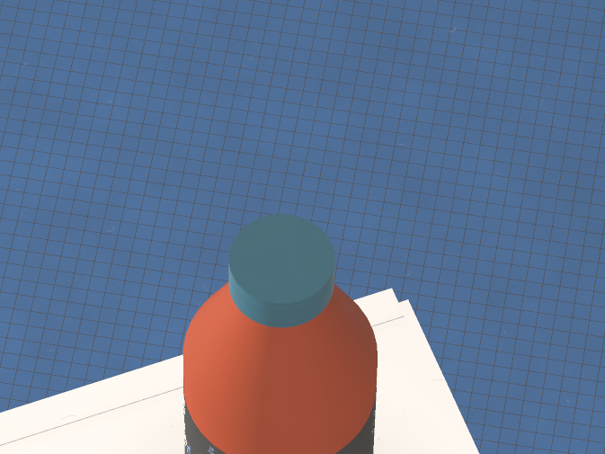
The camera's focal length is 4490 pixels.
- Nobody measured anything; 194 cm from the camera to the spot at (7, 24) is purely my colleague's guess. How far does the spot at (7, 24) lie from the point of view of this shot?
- 328 cm
